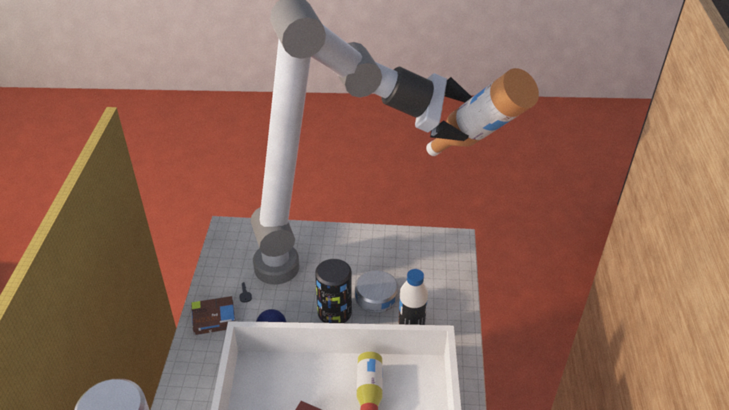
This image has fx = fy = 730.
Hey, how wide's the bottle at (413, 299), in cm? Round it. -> Close to 5 cm.
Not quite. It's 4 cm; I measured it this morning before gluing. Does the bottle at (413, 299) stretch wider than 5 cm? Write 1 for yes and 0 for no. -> 0
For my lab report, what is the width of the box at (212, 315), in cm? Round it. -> 6 cm
